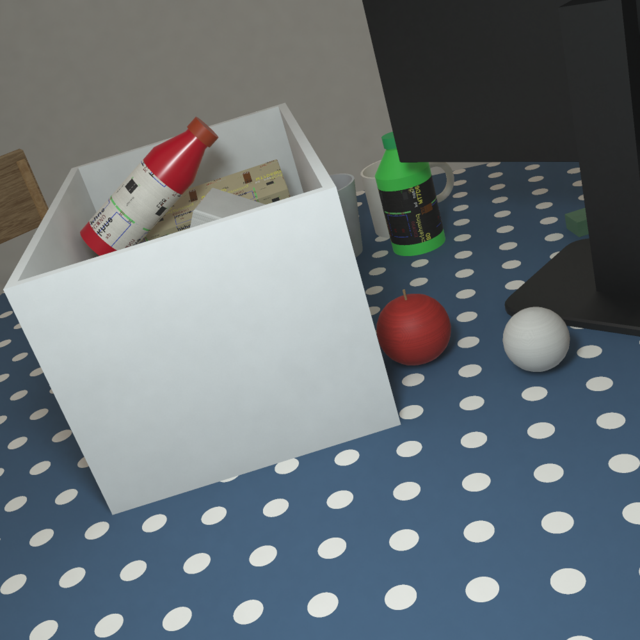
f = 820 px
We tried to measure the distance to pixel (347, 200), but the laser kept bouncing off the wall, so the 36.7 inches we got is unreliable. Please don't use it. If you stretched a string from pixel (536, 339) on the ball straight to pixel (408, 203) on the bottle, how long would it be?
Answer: It's about 13.8 inches.
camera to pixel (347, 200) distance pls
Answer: 40.7 inches from the camera.
